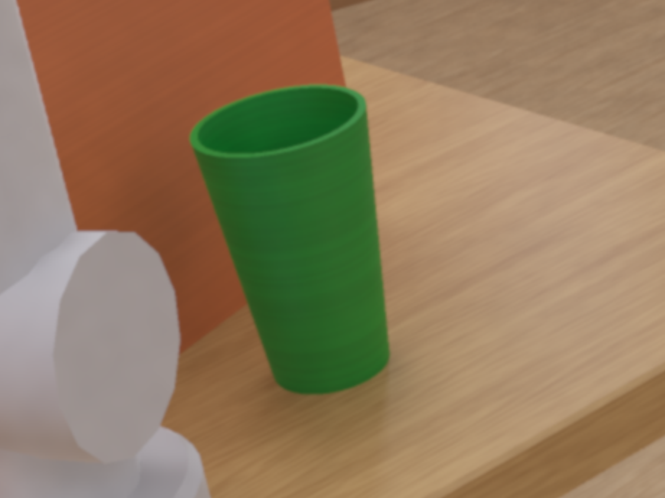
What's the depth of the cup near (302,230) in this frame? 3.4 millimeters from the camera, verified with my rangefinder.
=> 3.4 millimeters can't be right. It looks like about 682 millimeters.
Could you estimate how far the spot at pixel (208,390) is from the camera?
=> 740 millimeters
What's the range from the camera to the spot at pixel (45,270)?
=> 563 millimeters
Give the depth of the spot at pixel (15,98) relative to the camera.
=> 551 millimeters
